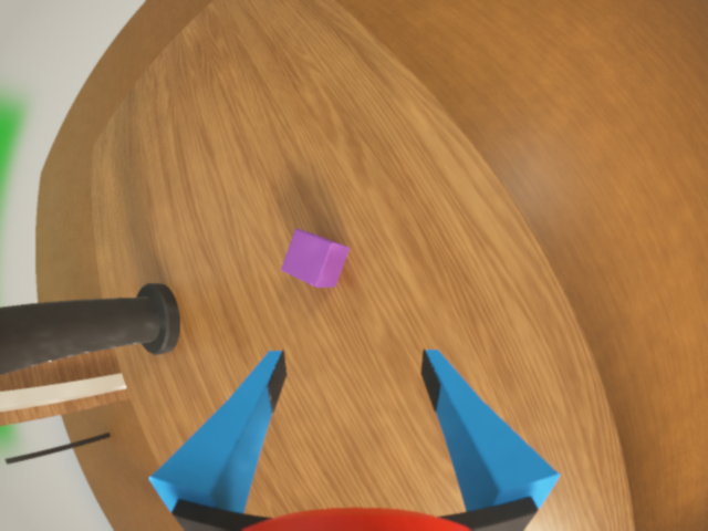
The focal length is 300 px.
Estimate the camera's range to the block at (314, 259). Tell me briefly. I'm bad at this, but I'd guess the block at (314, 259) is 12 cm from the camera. 21.7 cm from the camera.
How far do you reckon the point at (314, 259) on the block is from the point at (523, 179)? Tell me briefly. Roughly 78.1 cm in a straight line.
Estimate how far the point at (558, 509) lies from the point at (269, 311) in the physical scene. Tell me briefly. ~32.5 cm
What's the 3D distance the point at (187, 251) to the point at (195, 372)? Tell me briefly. Roughly 14 cm in a straight line.
